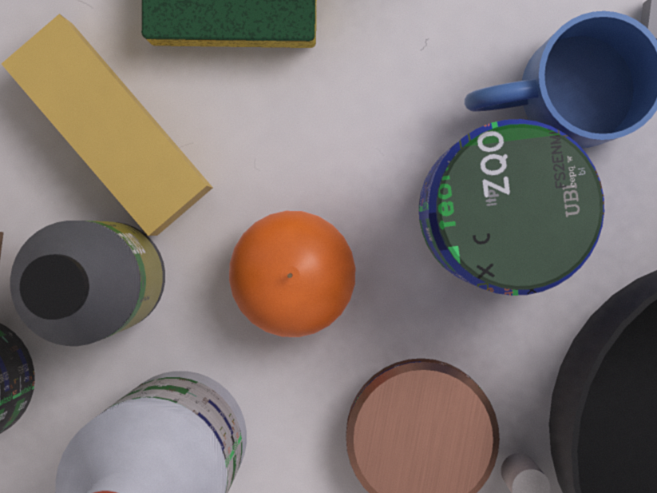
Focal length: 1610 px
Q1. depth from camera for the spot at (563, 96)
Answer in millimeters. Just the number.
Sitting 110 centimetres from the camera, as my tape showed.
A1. 1100

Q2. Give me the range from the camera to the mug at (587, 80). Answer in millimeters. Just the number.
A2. 1100

